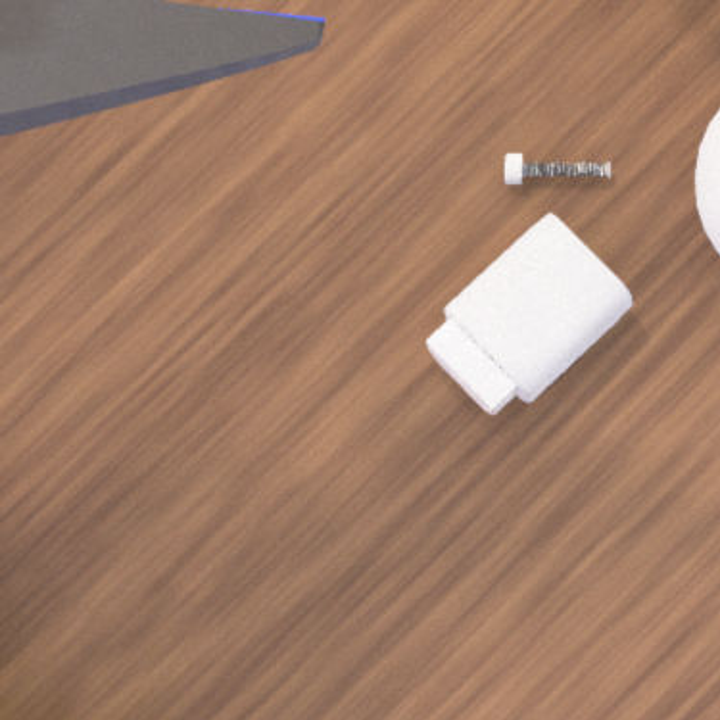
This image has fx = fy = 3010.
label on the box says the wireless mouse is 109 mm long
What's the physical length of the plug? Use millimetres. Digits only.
45
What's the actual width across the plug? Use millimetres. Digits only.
30
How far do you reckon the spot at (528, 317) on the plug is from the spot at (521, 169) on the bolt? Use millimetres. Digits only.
43
